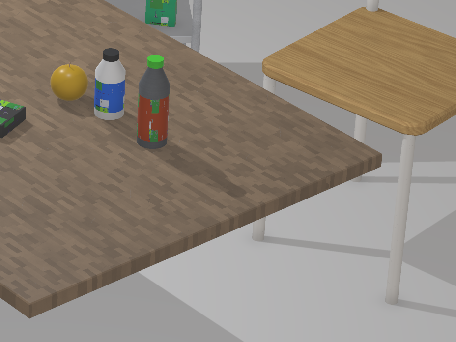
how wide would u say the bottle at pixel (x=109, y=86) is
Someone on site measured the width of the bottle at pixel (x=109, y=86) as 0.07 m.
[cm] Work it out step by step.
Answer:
True size ≈ 7.0 cm, as given
There's nothing to calculate: the width is 7.0 cm.
